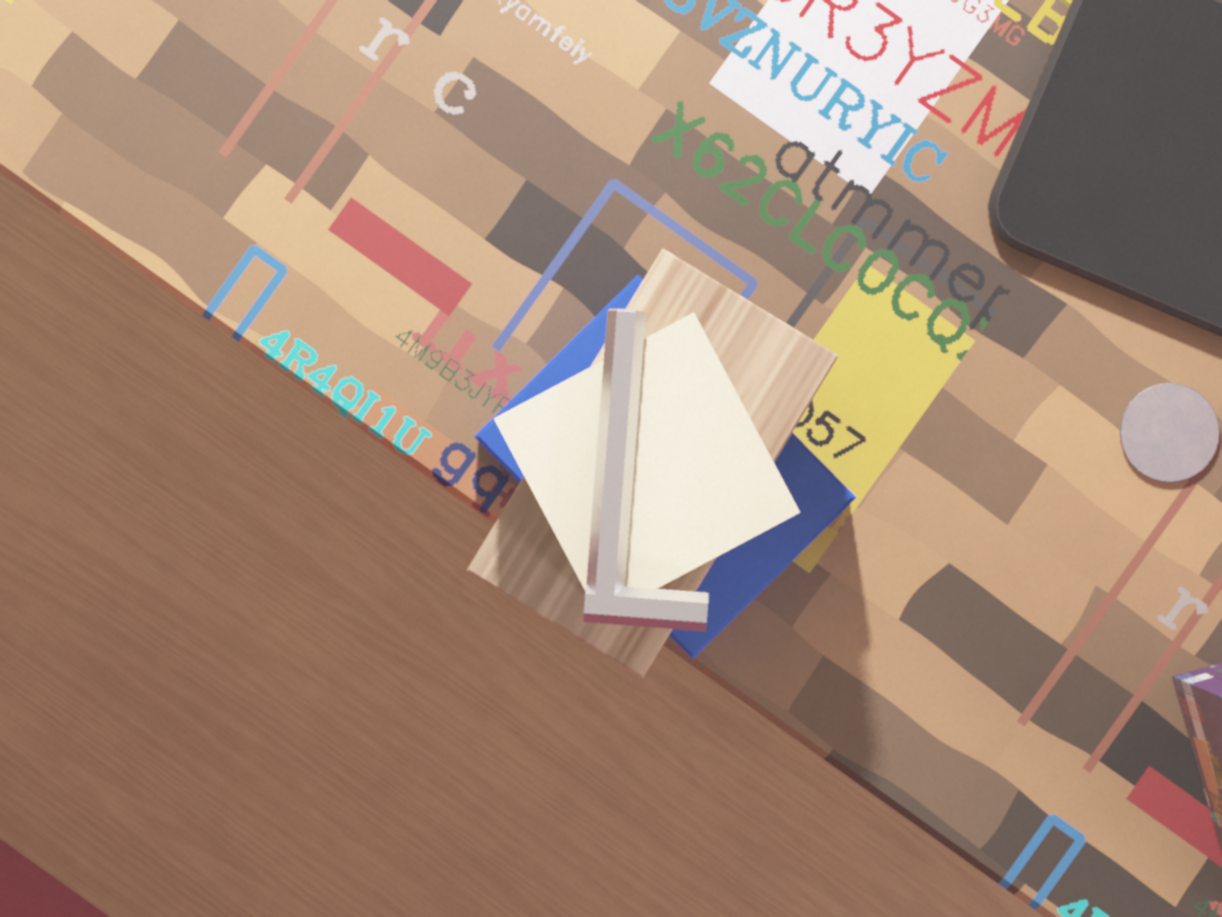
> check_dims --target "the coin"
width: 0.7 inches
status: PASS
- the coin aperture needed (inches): 0.7
